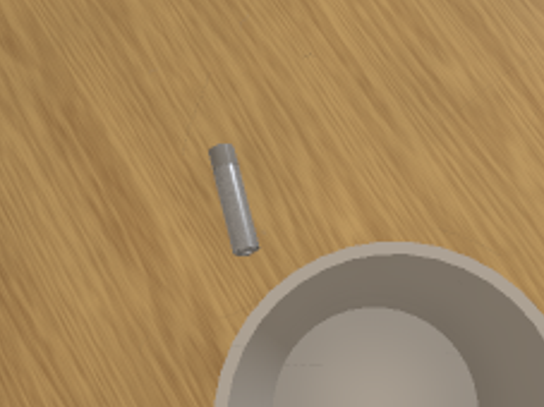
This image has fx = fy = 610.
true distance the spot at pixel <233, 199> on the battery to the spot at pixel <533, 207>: 118mm
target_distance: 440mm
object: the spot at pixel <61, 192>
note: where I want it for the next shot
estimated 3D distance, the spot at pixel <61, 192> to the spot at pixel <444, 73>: 166mm
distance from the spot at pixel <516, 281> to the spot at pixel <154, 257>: 143mm
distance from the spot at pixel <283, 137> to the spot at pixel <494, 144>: 86mm
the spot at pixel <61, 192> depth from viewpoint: 259mm
